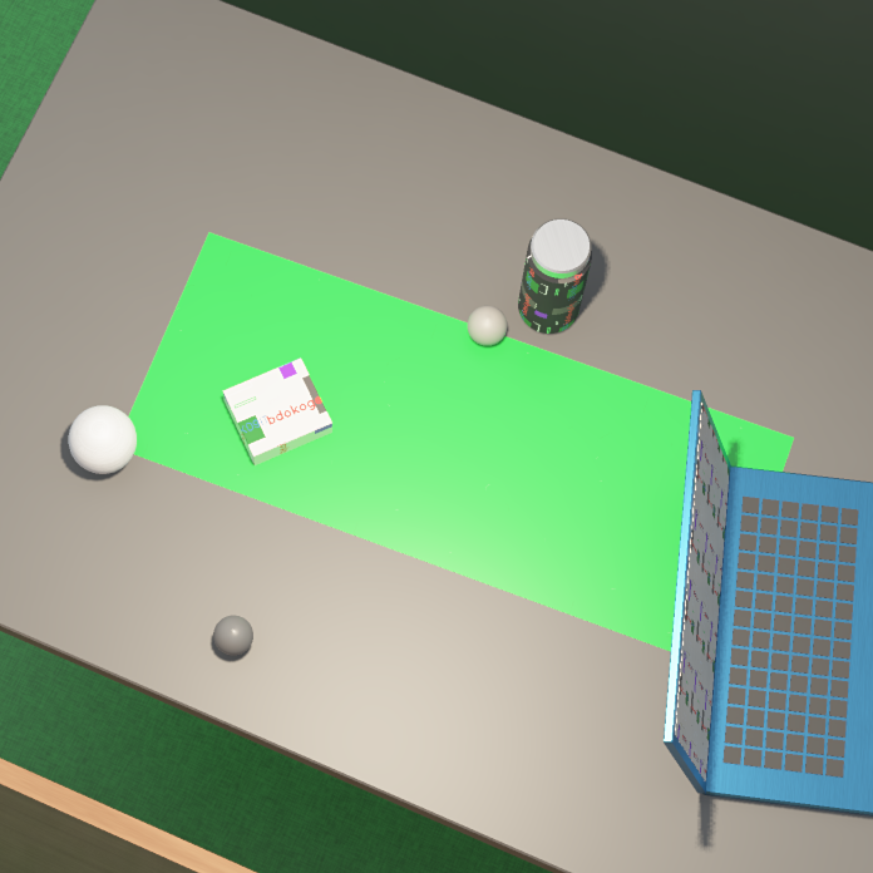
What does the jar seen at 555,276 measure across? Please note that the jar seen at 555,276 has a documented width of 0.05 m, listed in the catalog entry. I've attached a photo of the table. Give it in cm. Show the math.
Real span ≈ 5.0 cm, as given
No estimate is needed, so the answer is 5.0 cm.
